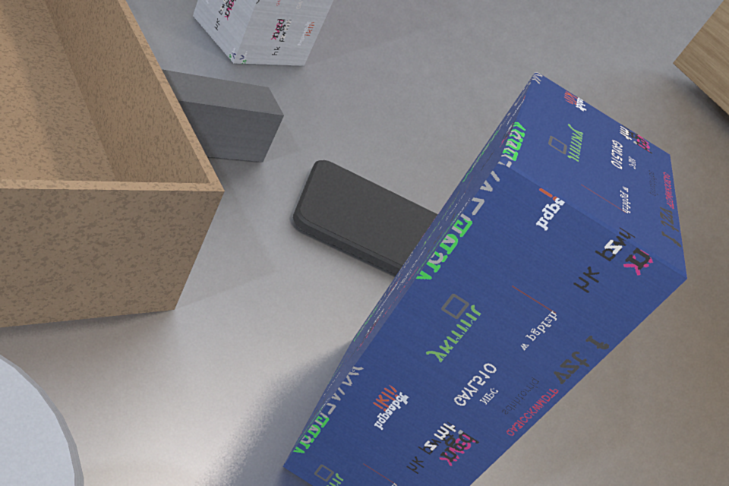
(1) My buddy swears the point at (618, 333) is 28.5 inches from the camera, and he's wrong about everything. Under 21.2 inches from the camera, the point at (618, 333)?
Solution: Yes
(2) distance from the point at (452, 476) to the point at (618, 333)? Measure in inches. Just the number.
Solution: 3.6
